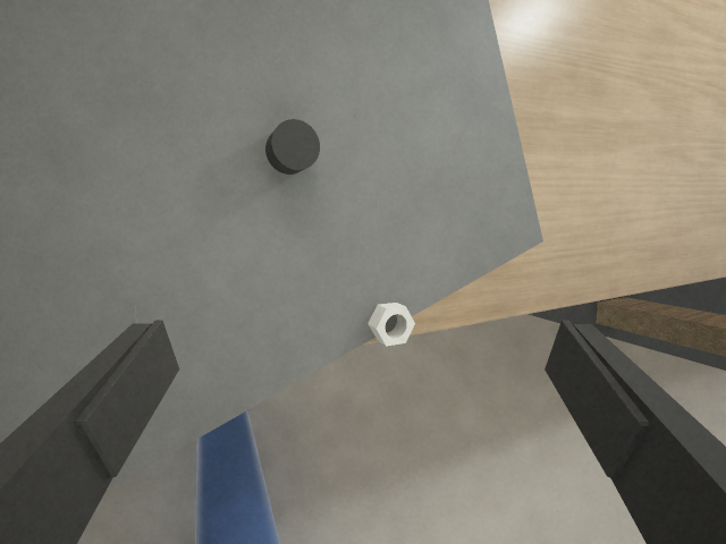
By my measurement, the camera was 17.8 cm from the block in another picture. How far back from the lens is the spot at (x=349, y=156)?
about 29 cm

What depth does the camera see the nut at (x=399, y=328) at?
about 31.9 cm

